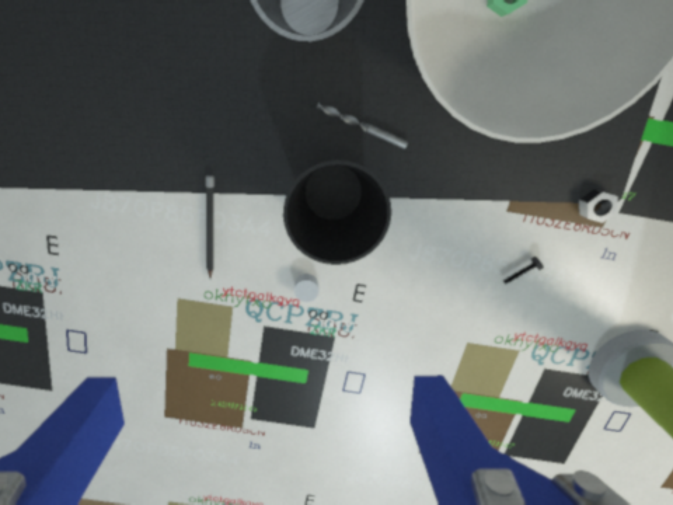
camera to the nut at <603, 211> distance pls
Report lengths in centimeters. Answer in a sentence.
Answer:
The nut at <603, 211> sits about 39.6 cm away.
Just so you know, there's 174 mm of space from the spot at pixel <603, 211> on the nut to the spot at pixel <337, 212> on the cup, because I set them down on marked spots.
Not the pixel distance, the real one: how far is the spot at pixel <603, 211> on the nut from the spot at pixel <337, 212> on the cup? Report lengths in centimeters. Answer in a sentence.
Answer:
It comes to 17.4 cm.
